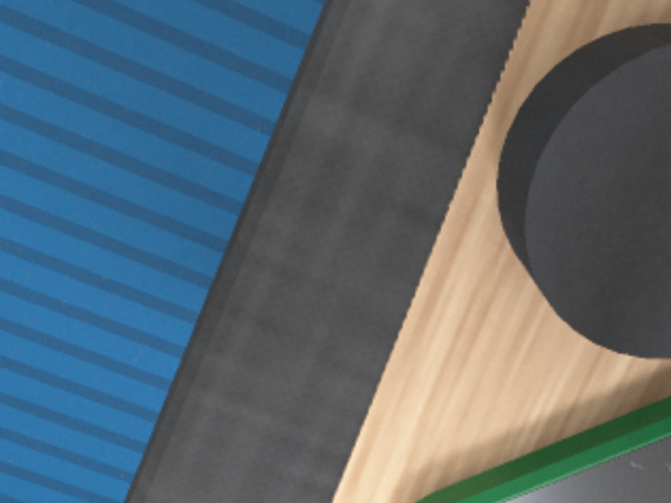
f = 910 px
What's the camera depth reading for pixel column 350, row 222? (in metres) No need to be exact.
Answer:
0.13 m
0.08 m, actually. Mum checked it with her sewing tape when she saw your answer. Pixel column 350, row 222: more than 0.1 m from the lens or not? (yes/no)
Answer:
no
